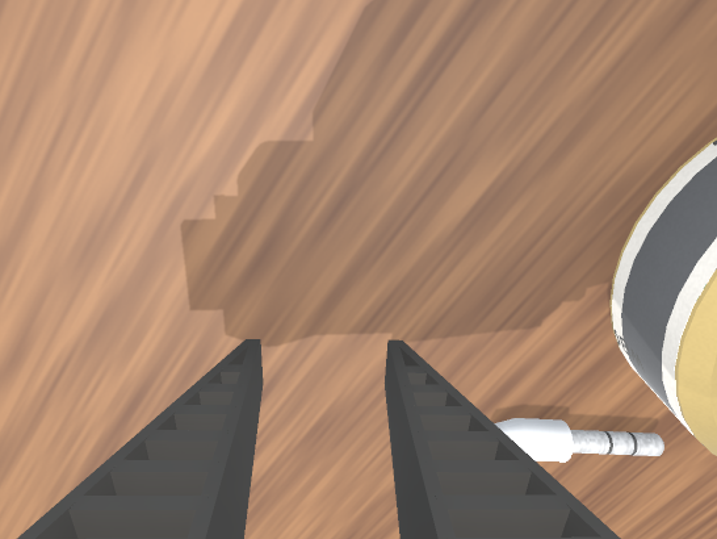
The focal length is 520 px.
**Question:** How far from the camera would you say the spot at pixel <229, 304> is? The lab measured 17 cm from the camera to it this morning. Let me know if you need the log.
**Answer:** 17 cm

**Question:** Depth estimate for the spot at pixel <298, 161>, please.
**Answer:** 15.1 cm

